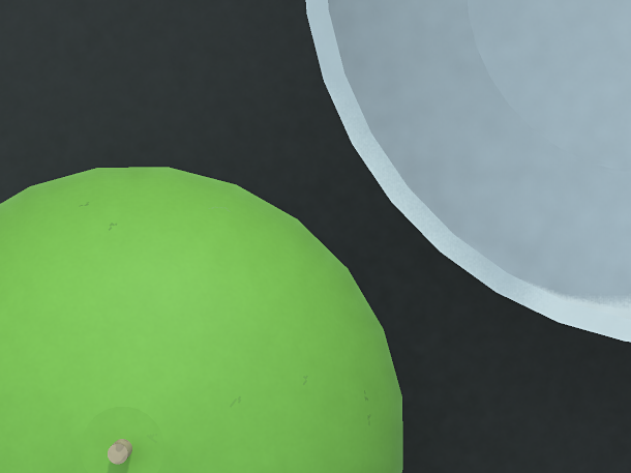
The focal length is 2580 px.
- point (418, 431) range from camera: 394 millimeters
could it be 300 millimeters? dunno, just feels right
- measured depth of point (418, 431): 394 millimeters
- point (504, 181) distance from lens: 380 millimeters
